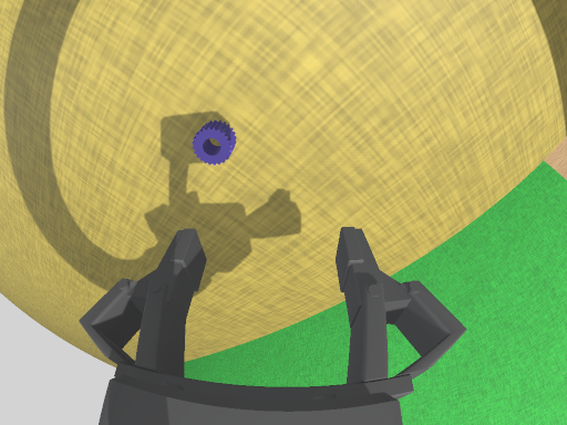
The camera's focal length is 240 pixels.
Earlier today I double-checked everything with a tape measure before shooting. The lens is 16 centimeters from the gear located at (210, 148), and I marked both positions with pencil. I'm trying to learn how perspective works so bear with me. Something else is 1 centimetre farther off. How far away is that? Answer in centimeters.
17

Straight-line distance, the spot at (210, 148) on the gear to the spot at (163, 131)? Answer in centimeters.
4.1

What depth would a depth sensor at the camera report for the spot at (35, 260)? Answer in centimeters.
29.1

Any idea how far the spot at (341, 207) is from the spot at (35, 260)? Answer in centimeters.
54.2

